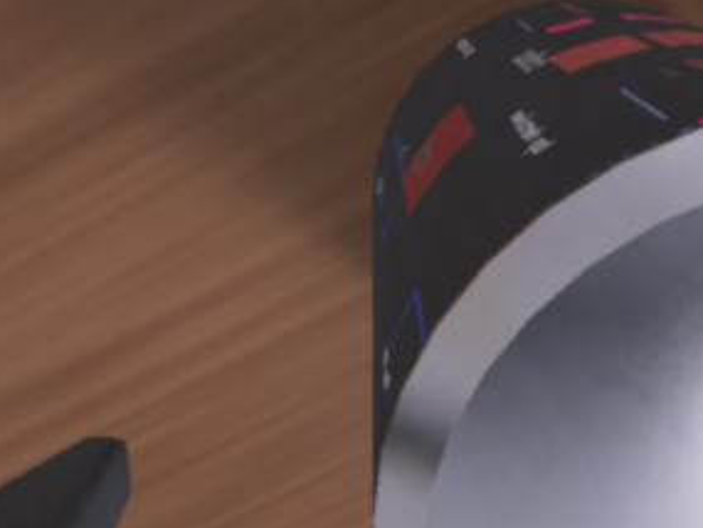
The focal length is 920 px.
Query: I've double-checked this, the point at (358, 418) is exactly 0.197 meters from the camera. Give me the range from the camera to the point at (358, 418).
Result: 0.197 meters
